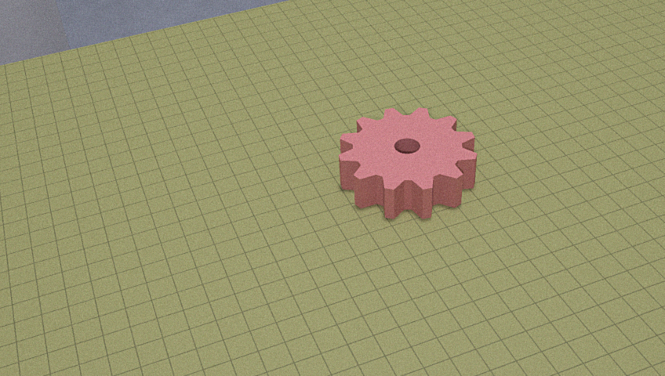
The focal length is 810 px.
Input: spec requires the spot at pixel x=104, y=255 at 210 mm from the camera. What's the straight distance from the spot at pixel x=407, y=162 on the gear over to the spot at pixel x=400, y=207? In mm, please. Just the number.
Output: 16
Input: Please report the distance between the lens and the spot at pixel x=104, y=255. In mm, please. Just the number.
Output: 280
